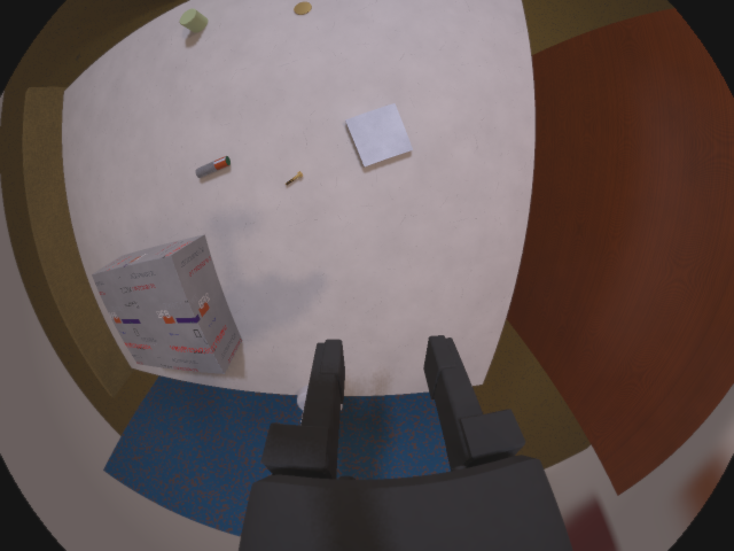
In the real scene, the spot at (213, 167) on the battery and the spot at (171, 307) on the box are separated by 8 in, point to point.
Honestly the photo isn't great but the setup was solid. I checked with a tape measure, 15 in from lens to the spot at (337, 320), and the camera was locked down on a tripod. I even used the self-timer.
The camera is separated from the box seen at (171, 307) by 11 in.
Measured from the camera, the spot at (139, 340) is 12 in away.
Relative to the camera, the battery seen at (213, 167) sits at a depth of 10 in.
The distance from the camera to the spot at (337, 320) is 15 in.
